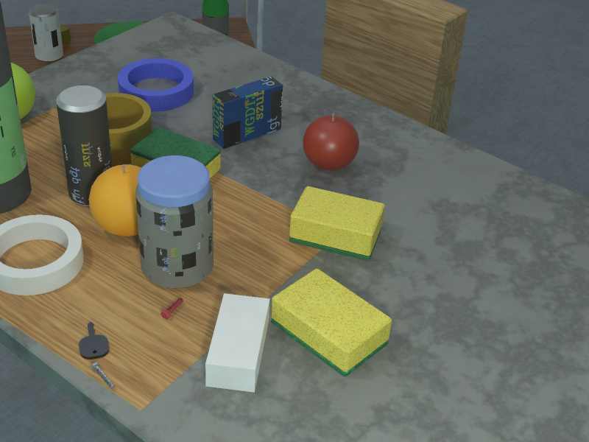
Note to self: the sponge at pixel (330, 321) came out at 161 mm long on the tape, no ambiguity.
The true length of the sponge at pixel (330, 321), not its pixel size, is 161 mm.
